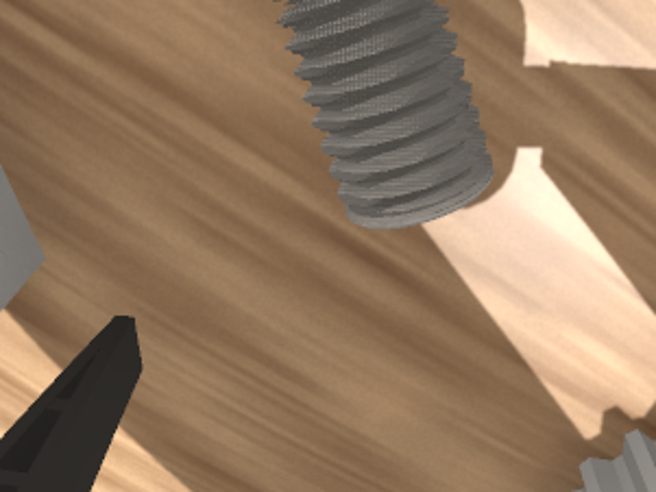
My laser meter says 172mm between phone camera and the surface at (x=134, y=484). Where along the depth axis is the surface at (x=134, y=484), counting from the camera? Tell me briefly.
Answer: The depth is 172mm.
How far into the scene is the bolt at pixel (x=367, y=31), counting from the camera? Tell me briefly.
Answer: 88mm from the camera.
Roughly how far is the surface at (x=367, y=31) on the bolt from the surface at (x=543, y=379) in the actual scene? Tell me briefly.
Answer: Straight line: 94mm.
